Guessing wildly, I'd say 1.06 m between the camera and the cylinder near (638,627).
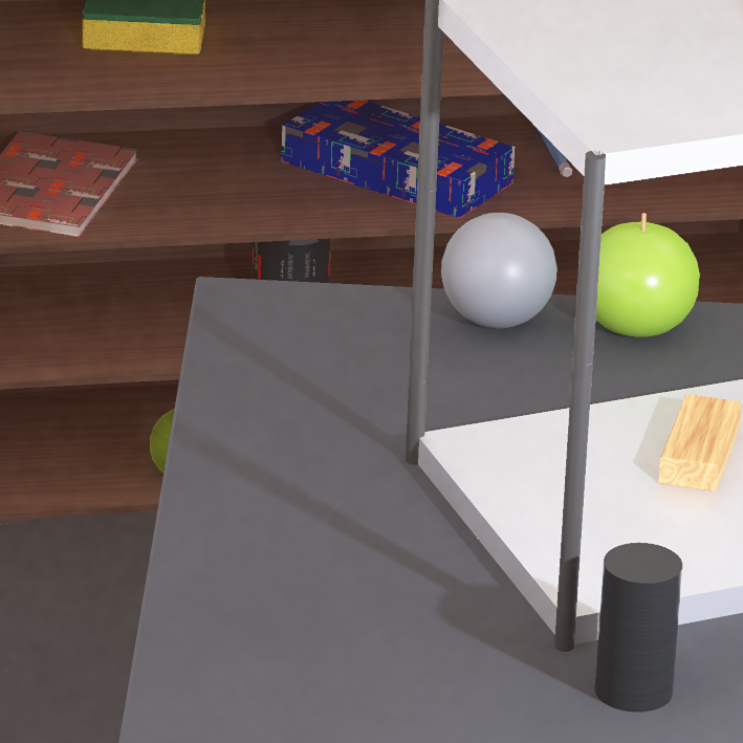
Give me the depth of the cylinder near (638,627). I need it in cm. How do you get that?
Actual size: about 8.4 cm
Endpoints: (632, 710), (644, 543)
Apparent size = sqrt((644 - 632)^2 + (710 - 543)^2) = 167 px
Focal length: about 4390 px
Depth = focal length * actual size / apparent size = 4390 * 8.4 / 167 = 220.8 cm
